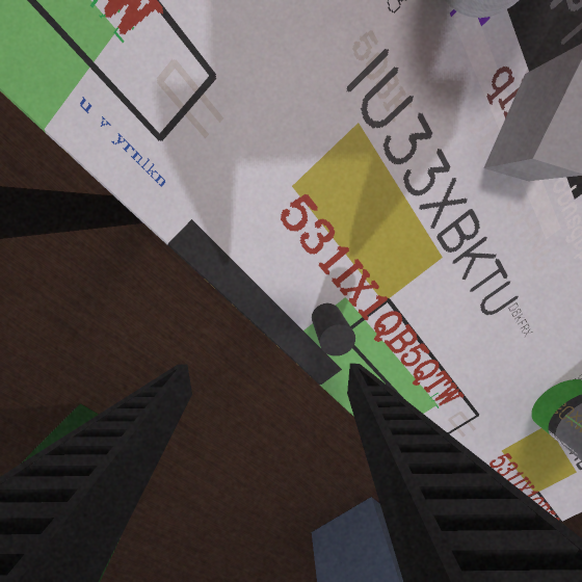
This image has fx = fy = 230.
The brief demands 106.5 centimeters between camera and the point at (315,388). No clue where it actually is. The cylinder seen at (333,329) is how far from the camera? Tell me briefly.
Around 14.1 centimeters.
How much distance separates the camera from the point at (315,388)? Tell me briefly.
Approximately 131.4 centimeters.
